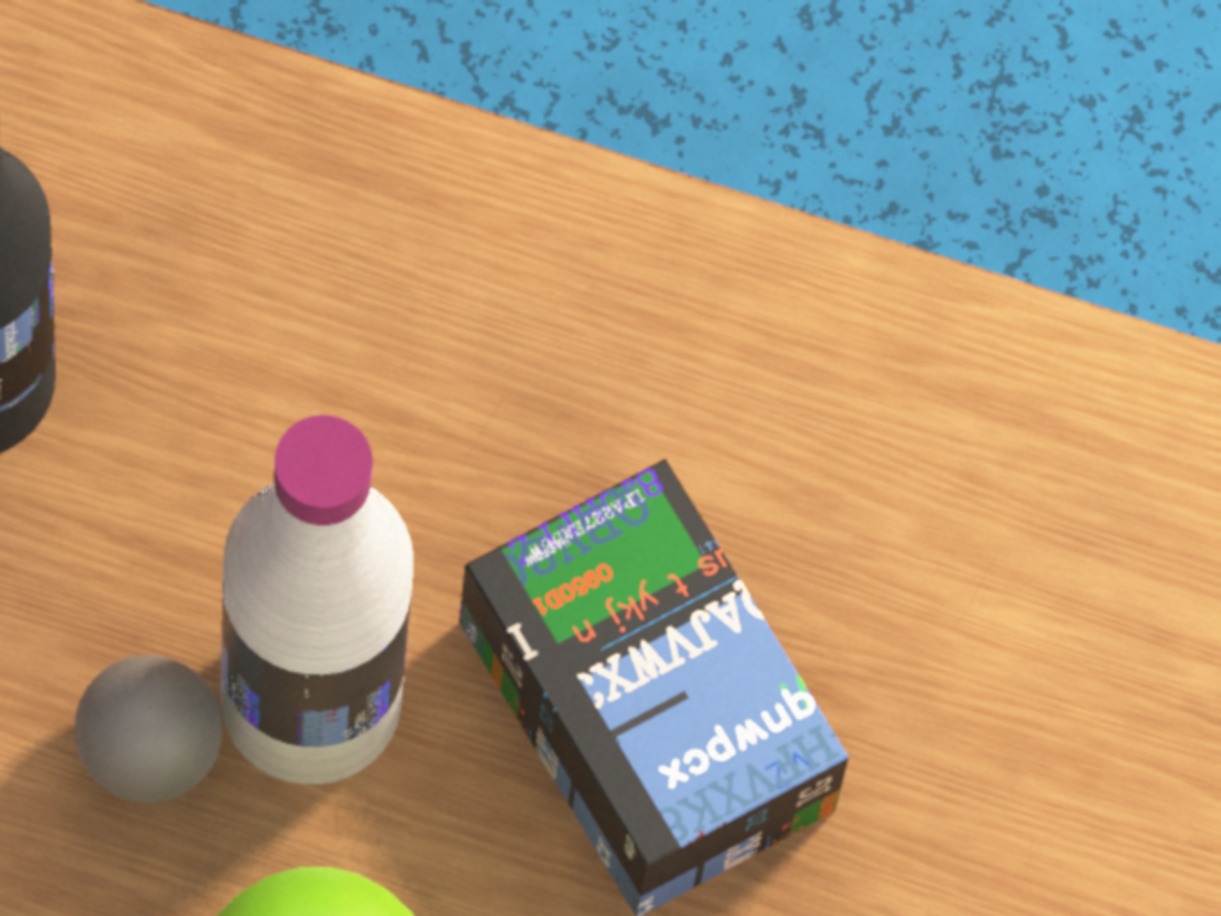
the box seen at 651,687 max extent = 13 centimetres
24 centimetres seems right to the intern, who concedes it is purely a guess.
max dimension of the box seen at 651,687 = 13 centimetres
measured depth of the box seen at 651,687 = 272 centimetres
